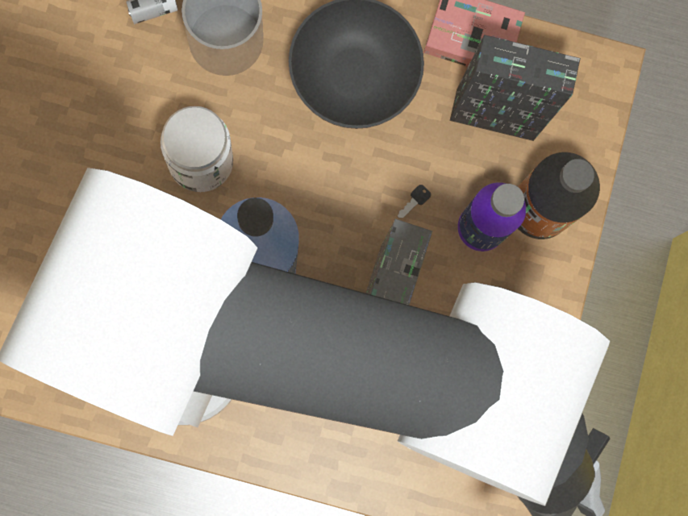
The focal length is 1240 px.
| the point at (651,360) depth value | 215.9 centimetres |
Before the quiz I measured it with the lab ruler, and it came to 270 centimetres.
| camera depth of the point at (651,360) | 270 centimetres |
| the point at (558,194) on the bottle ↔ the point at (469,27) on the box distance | 30.9 centimetres |
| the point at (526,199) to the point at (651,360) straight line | 124.2 centimetres |
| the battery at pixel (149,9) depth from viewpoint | 167 centimetres |
